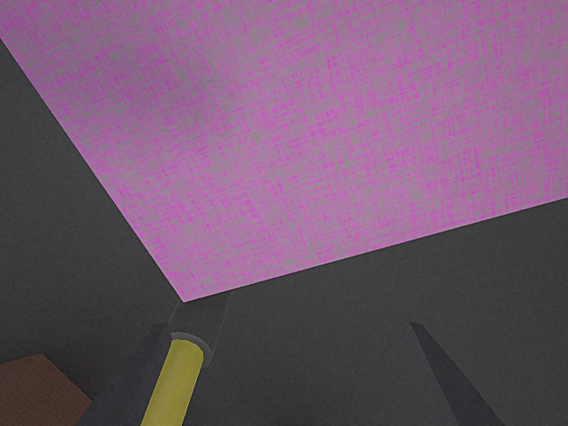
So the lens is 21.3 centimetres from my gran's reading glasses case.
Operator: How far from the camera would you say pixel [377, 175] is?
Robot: 35.9 centimetres
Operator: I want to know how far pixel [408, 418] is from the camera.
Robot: 156.2 centimetres
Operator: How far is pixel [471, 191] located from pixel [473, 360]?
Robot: 132.6 centimetres
